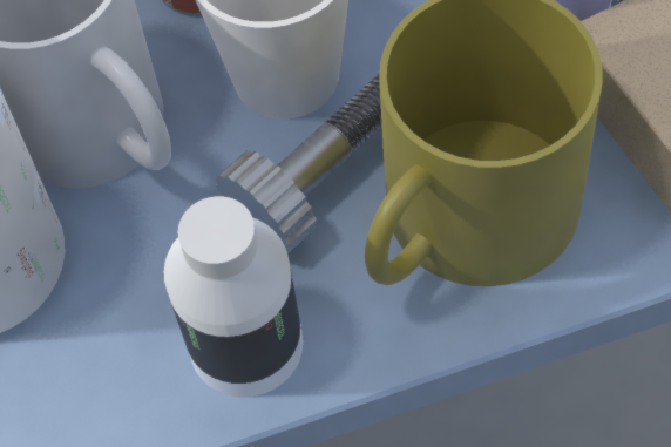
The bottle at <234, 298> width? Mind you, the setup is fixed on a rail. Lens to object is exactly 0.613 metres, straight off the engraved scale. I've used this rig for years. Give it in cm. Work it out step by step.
Depth = 61.3 cm (given)
Edge pixels: (176, 315), (291, 277)
Size in the image = √((291 - 176)² + (315 - 277)²) = 121 px
Focal length ≈ 1510 px
Physical size = depth · size in the image / focal length = 61.3 · 121 / 1510 = 4.9 cm
